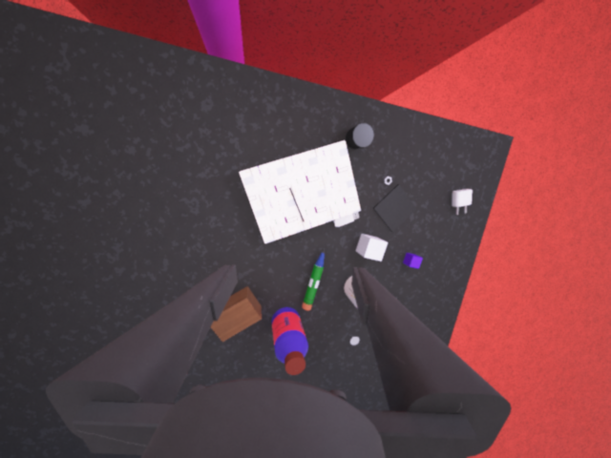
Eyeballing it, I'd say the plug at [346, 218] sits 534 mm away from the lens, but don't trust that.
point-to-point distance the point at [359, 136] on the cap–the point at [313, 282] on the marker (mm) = 260
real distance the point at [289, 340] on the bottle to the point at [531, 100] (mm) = 1834
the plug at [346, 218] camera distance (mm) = 408
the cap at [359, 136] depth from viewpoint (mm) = 356
